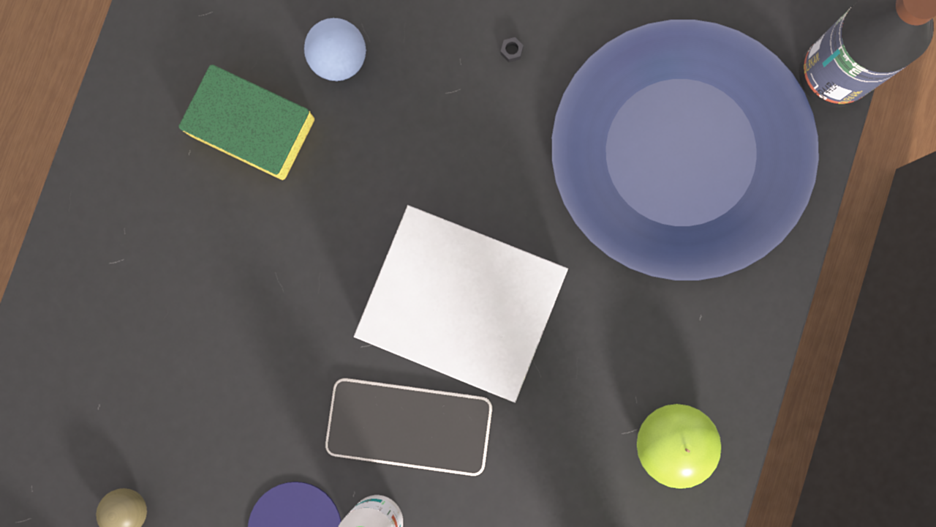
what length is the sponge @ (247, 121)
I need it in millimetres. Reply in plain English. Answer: Along its longest axis, the sponge @ (247, 121) measures 109 mm.
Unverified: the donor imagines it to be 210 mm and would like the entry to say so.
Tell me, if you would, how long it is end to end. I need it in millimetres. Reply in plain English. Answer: The true length of the sponge @ (247, 121), not its pixel size, is 109 mm.
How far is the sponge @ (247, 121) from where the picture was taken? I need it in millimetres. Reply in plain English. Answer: The range from the camera to the sponge @ (247, 121) is 856 mm.
